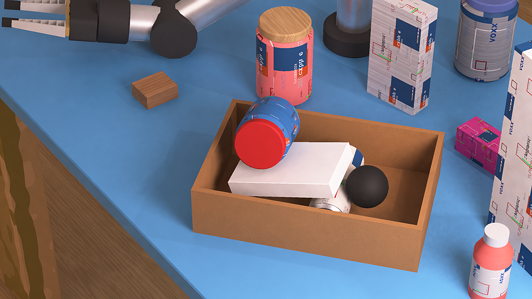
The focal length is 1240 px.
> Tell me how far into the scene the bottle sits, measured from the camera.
1.5 m
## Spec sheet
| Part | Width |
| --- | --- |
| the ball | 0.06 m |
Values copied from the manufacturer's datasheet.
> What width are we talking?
0.06 m
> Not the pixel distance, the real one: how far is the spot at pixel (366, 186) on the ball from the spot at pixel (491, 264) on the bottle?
0.21 m
